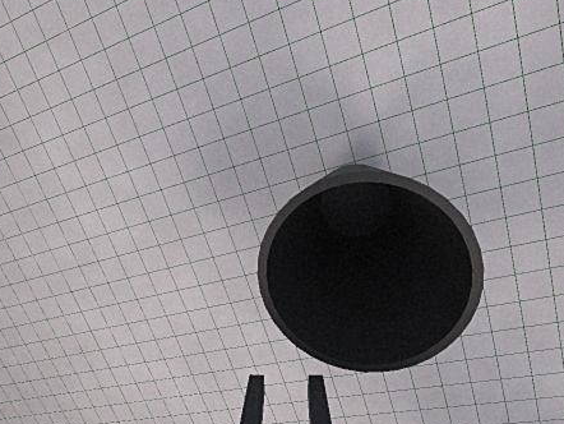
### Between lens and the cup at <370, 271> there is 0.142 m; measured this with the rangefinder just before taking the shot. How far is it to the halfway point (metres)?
0.071 m

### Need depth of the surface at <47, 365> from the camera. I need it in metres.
Approximately 0.258 m

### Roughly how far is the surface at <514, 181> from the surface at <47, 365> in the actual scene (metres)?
Approximately 0.348 m

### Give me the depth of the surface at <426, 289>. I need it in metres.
Approximately 0.107 m

